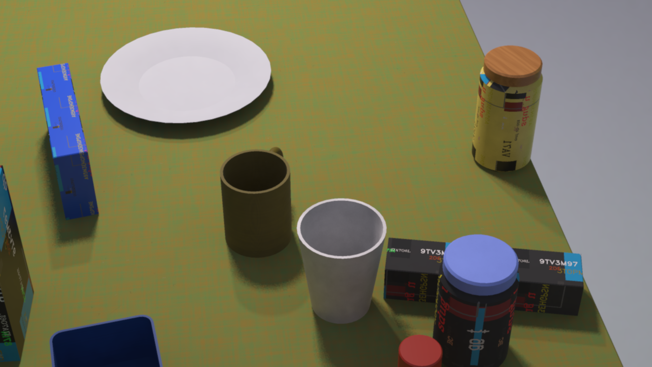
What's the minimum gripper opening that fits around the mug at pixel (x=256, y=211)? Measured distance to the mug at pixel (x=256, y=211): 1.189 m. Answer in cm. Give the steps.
Depth = 118.9 cm (given)
Endpoints: (222, 205), (290, 200)
Size in the image = sqrt((290 - 222)**2 + (205 - 200)**2) = 68 px
Focal length ~ 1080 px
Actual size = depth * size in the image / focal length = 118.9 * 68 / 1080 = 7.5 cm
